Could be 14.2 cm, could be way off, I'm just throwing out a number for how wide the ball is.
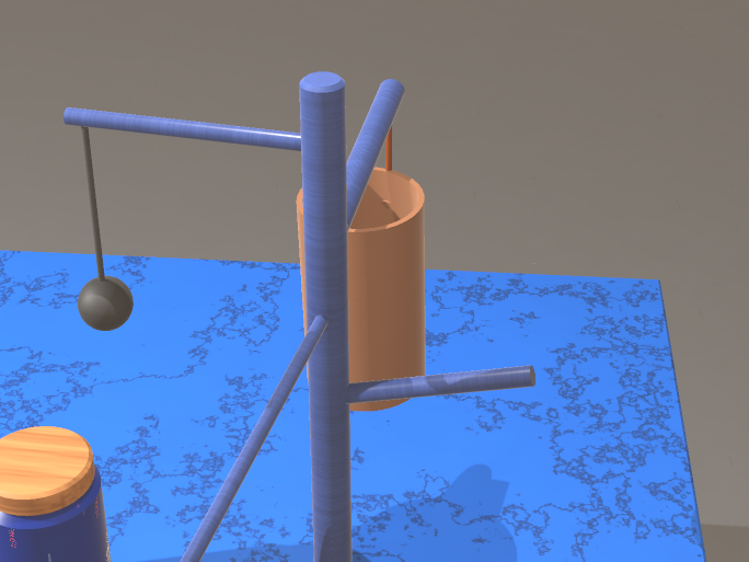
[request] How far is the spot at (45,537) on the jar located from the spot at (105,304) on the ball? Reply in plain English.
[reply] That's roughly 16.2 cm.
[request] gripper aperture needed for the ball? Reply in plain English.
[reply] About 2.6 cm.
